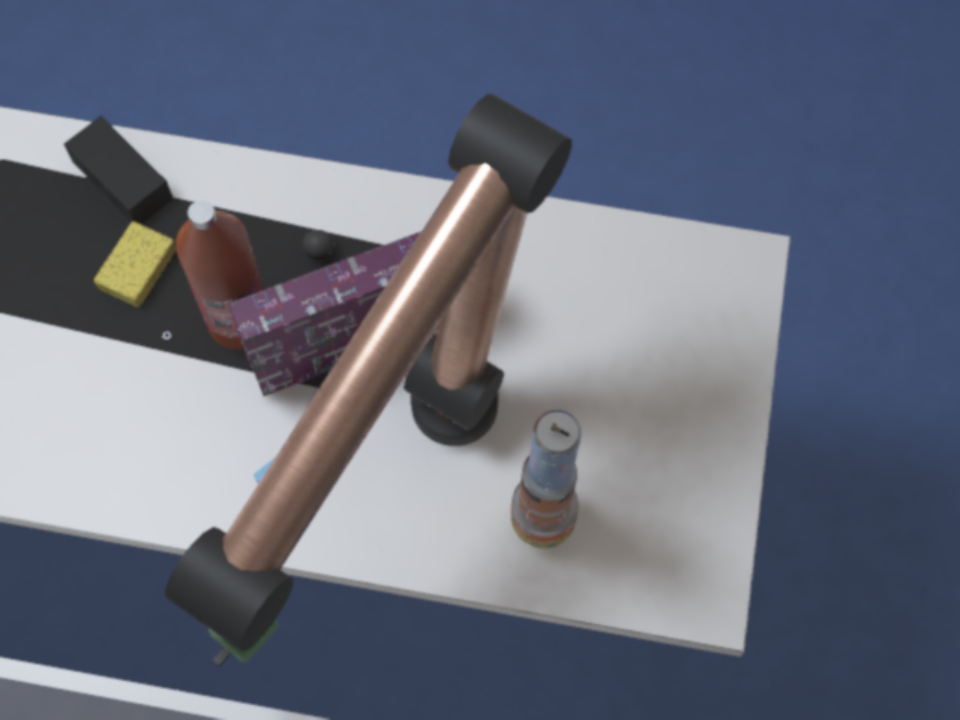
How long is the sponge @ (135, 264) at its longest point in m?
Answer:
0.11 m
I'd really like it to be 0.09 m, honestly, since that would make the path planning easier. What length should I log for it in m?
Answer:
0.11 m
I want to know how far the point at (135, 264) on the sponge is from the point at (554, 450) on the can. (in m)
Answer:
0.72 m
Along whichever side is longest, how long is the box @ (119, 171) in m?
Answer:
0.16 m
